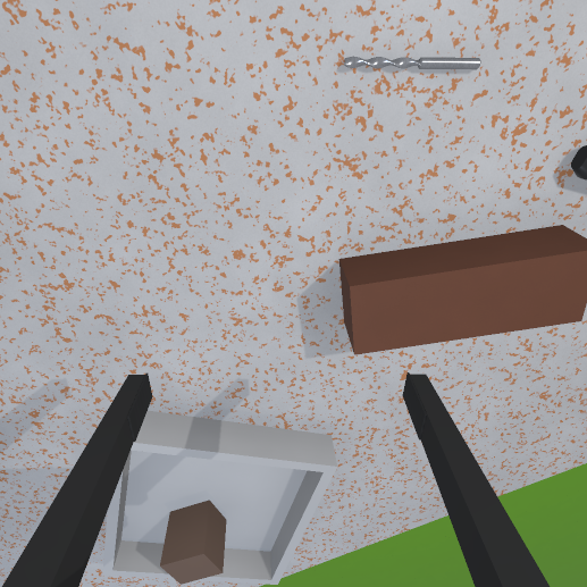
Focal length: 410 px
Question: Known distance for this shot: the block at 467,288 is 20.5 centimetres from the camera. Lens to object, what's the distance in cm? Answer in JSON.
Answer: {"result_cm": 20.5}

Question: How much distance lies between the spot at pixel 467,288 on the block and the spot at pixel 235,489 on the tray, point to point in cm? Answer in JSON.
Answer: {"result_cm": 23.6}

